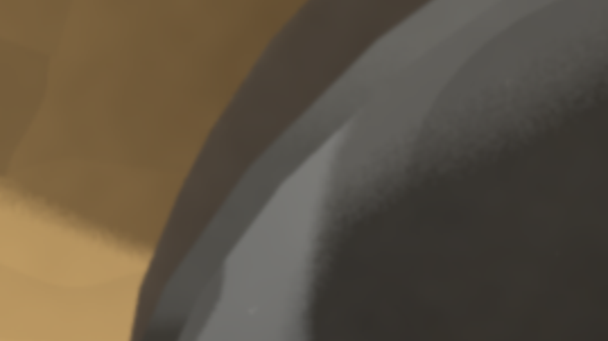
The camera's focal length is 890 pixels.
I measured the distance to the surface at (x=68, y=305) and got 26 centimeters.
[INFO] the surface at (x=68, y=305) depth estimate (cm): 26
